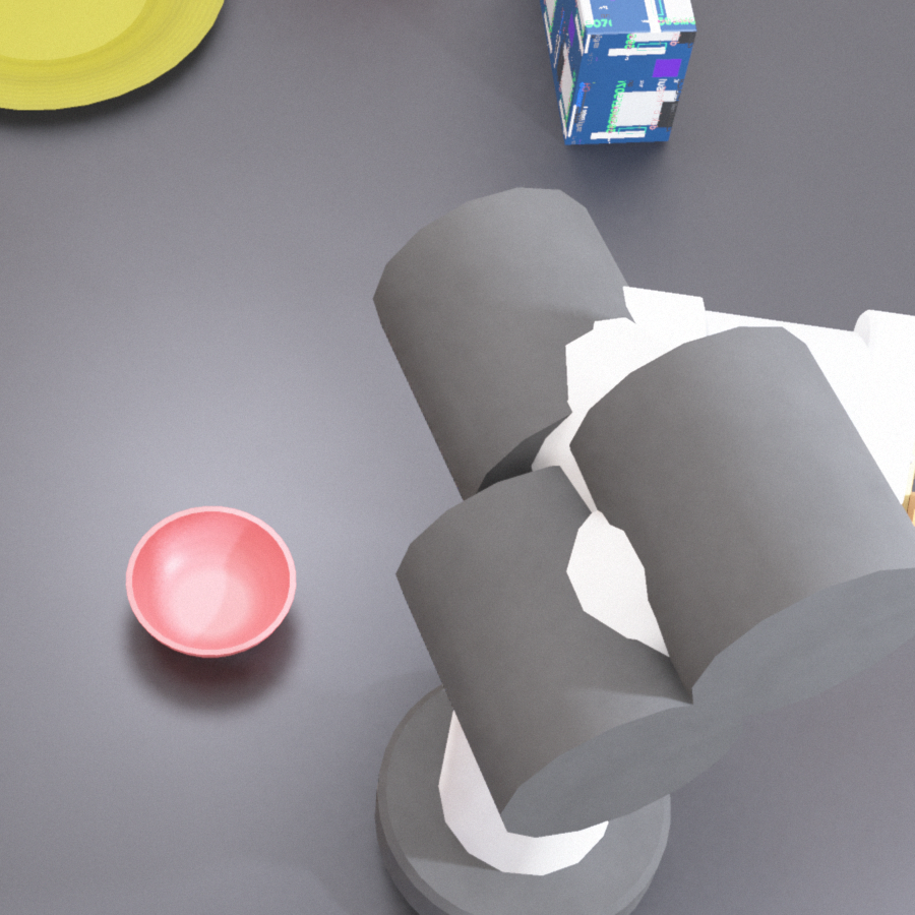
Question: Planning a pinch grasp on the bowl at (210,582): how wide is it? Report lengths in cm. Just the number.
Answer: 8.5

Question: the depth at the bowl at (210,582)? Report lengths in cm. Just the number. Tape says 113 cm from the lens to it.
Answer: 113

